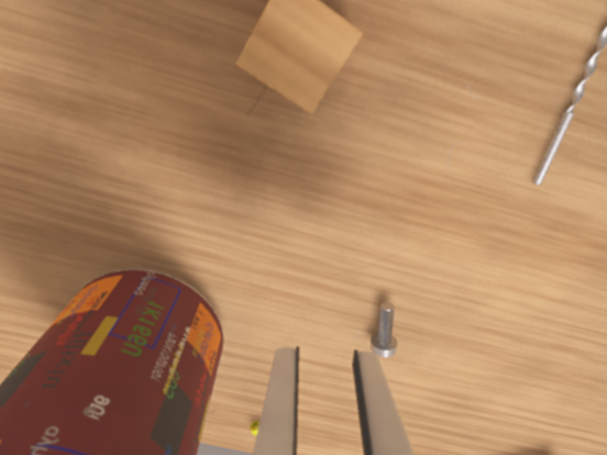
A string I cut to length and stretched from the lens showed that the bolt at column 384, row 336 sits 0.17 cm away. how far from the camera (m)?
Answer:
About 0.172 metres, going by the photo. Is 0.17 cm a typo?
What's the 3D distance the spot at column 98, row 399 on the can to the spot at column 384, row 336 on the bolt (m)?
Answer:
0.109 metres
